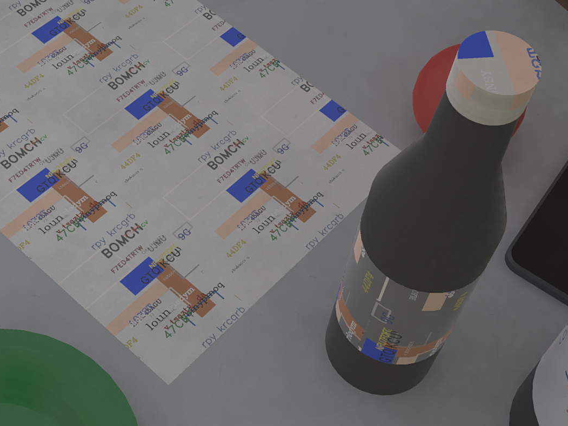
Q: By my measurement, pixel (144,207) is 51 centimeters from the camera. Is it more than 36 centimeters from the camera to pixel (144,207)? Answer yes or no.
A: Yes.
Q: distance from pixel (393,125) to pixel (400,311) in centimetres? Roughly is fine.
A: I get 18 centimeters.
